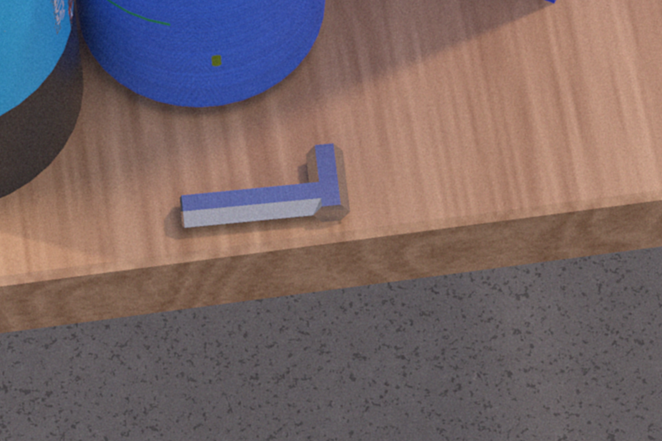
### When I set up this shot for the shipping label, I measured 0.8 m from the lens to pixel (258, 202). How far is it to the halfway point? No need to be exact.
0.4 m

